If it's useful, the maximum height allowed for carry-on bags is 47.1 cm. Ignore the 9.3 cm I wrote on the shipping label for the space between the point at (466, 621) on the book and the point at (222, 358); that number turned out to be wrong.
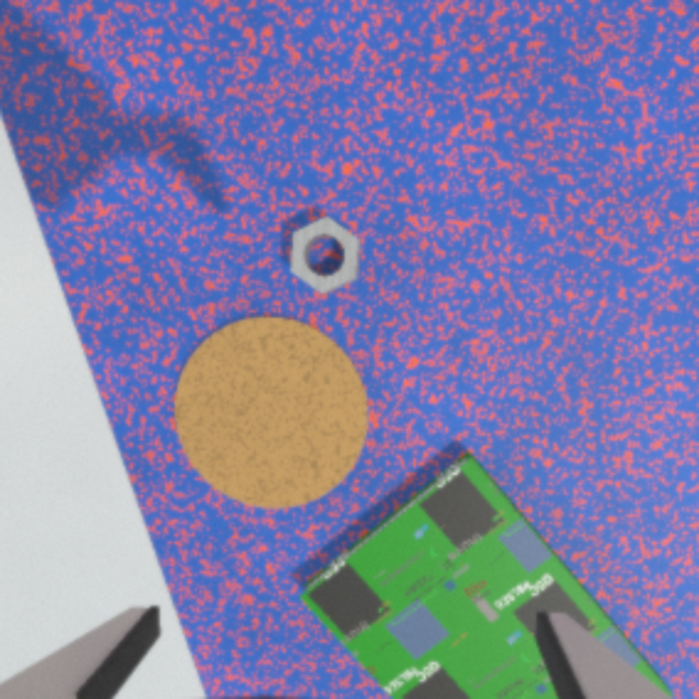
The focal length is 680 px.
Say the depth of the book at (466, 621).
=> 34.8 cm
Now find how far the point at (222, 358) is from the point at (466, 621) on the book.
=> 19.2 cm
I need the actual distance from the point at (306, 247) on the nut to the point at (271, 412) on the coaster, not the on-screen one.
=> 8.8 cm
